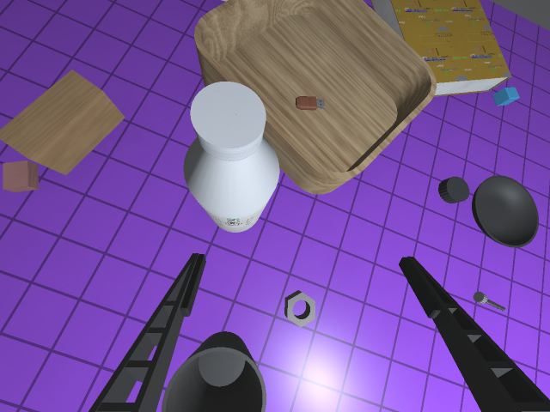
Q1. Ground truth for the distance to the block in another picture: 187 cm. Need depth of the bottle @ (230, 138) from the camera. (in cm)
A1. 9 cm

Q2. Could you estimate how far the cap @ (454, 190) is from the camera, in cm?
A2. 32.2 cm

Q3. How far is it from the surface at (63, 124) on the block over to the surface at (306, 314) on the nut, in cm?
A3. 32.2 cm

